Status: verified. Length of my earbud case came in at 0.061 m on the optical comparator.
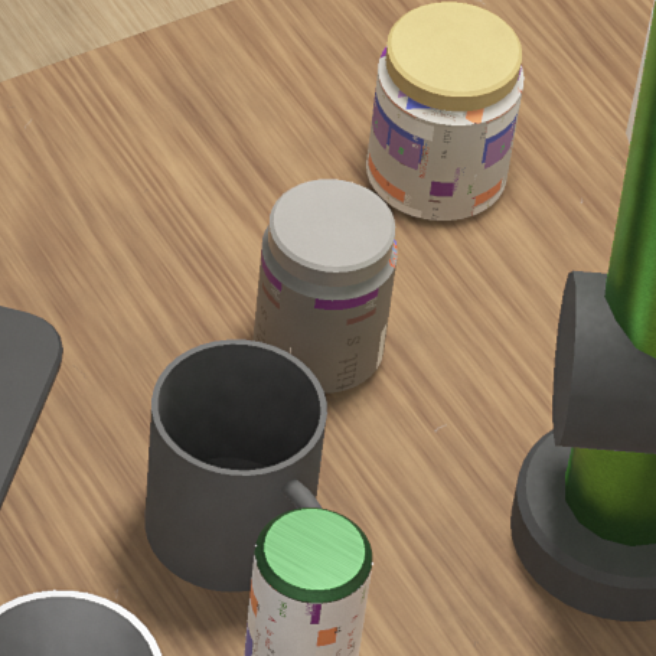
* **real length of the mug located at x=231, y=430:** 0.12 m
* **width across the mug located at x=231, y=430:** 0.08 m
